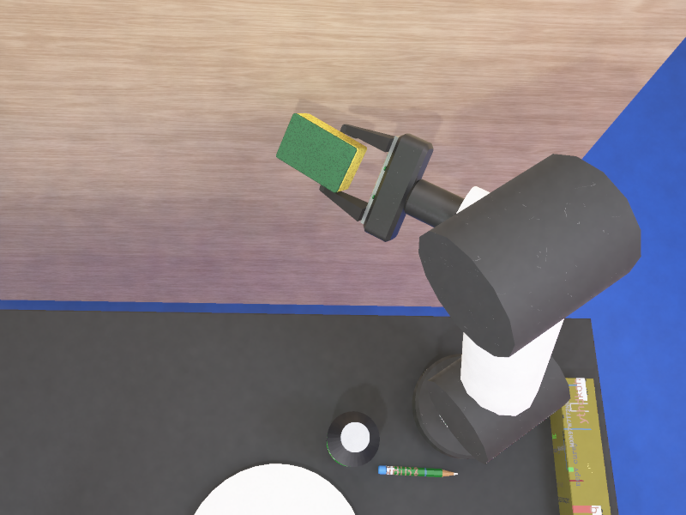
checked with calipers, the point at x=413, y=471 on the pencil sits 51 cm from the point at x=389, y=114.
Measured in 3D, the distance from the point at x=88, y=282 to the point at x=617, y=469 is 166 cm.
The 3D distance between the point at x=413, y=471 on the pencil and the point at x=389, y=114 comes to 51 cm.
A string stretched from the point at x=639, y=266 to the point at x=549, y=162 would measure 173 cm.
